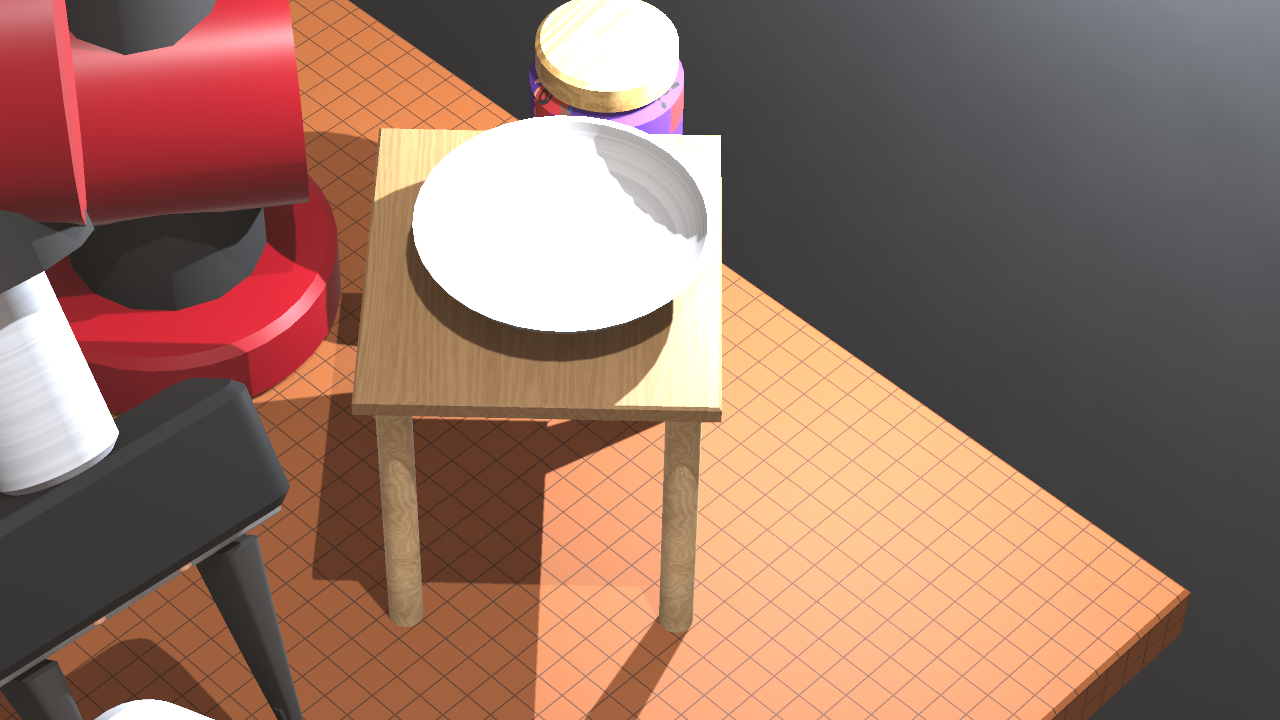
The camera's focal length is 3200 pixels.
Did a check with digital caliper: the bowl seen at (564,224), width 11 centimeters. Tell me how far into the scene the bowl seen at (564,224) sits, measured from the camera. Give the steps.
Real span = 11.0 cm (given)
Opposite edges: (412, 225), (715, 225)
Apparent span = 715 - 412 = 303 px
Depth = focal length * real span / apparent span = 3200 * 11.0 / 303 = 116.2 cm
